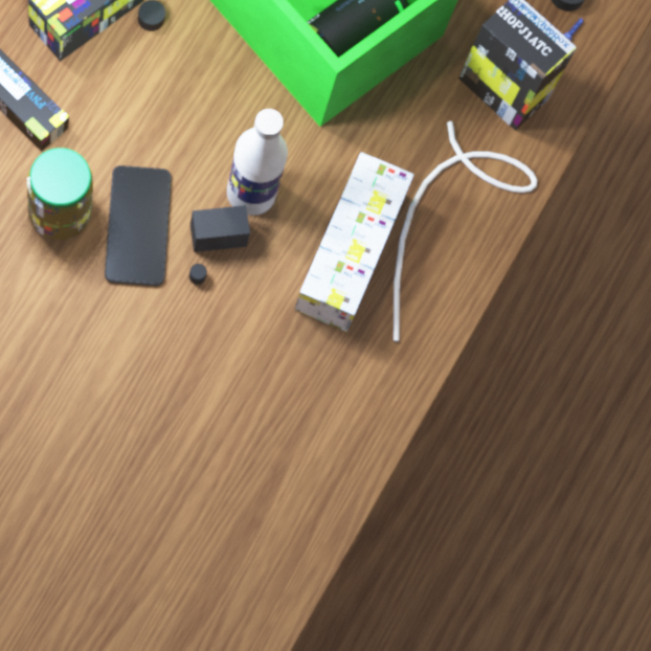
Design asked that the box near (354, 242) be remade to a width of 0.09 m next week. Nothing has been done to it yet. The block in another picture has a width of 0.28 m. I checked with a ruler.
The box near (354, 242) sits 2.64 m from the camera.
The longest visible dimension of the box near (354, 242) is 0.2 m.
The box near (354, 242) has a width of 0.07 m.
